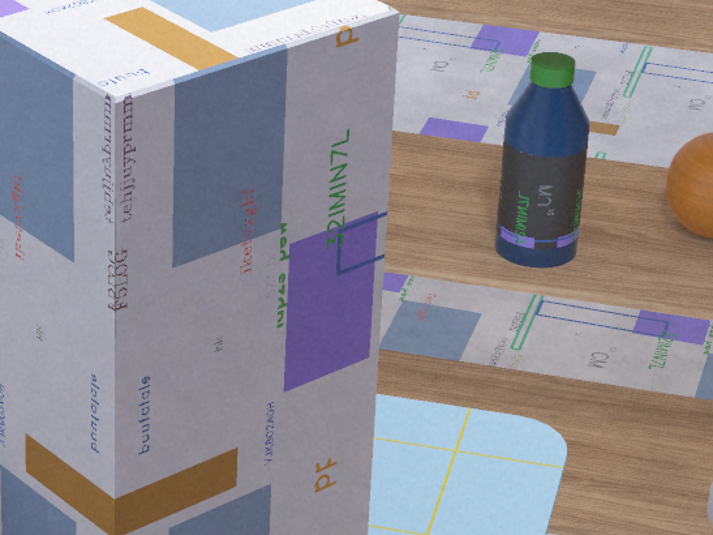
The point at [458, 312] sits 216.4 cm from the camera.
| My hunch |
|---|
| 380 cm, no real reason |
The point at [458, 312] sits 216.4 cm from the camera.
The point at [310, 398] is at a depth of 56.9 cm.
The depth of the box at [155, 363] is 53.1 cm.
